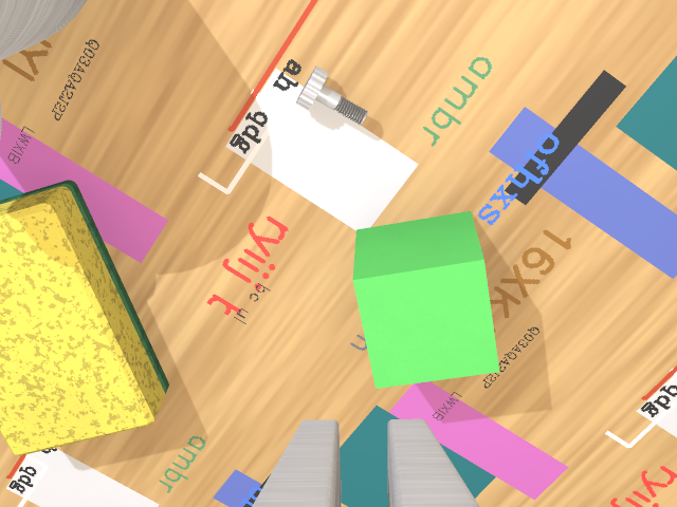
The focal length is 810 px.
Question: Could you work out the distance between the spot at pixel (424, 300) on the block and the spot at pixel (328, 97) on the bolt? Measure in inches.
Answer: 3

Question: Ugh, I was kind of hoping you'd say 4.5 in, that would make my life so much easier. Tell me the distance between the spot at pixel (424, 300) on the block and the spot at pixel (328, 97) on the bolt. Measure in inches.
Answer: 3

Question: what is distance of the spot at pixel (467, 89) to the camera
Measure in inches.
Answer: 11.2

